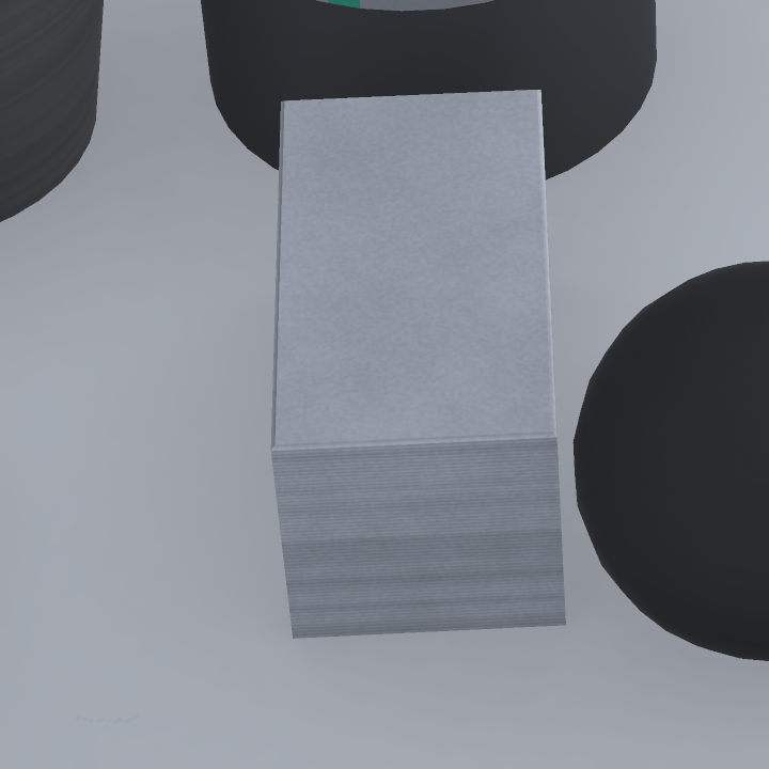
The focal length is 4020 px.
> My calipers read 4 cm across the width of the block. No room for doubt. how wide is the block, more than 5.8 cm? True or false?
False
